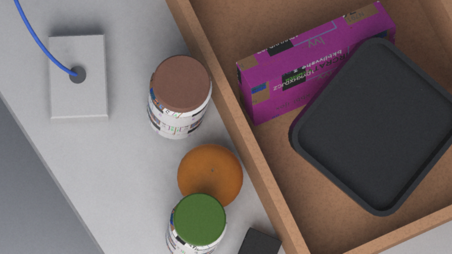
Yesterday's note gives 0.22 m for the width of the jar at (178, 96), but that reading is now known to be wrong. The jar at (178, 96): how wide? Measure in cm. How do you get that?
Depth ≈ 158.3 cm
Edges: (149, 88), (207, 105)
Apparent size = √((207 − 149)² + (105 − 88)²) = 60 px
Focal length ≈ 1410 px
Physical size = depth × apparent size ÷ focal length = 158.3 × 60 ÷ 1410 = 6.7 cm
